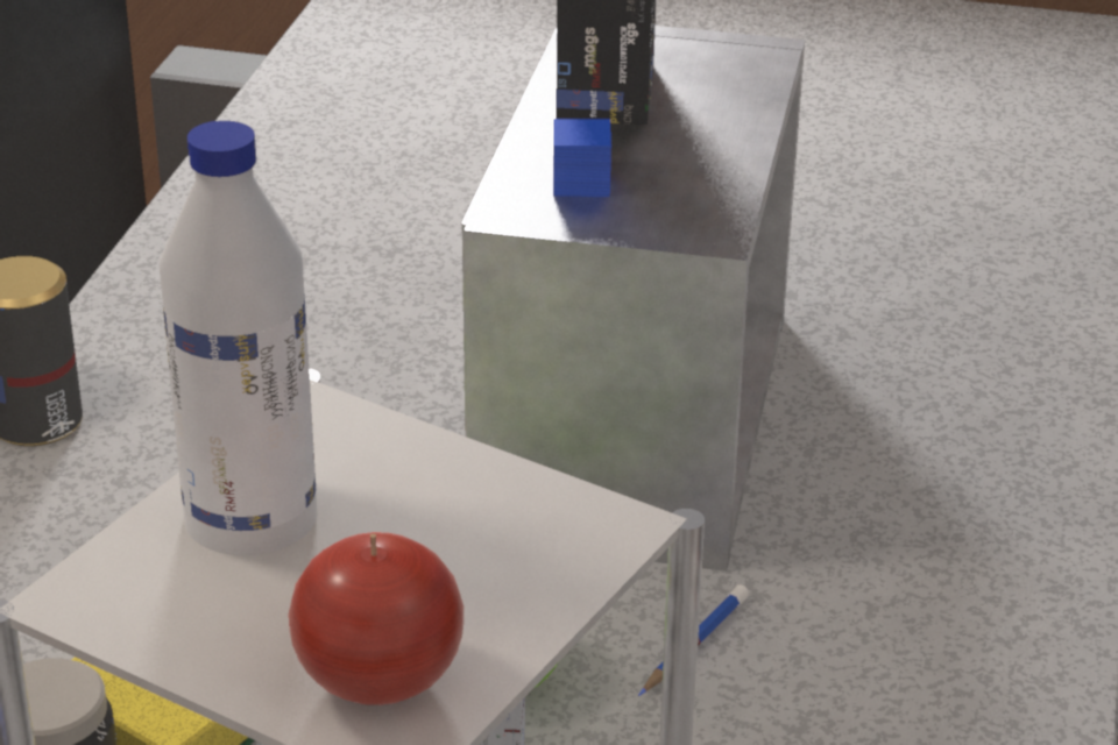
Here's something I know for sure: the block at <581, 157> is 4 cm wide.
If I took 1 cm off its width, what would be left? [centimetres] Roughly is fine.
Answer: 3 cm
